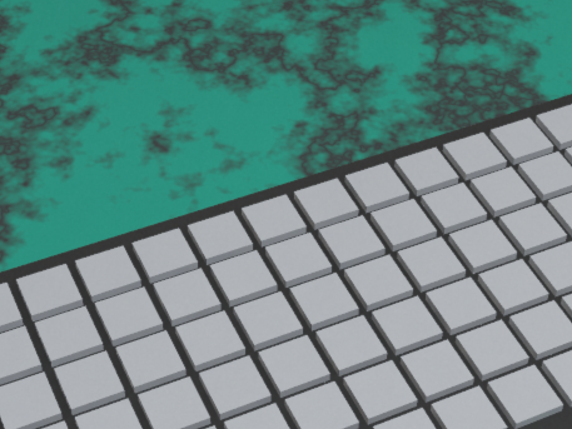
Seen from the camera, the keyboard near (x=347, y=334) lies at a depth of 39.9 cm.
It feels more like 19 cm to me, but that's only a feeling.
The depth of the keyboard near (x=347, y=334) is 39.9 cm.
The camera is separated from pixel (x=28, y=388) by 38.4 cm.
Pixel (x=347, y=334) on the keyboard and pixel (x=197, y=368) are 4.6 cm apart.
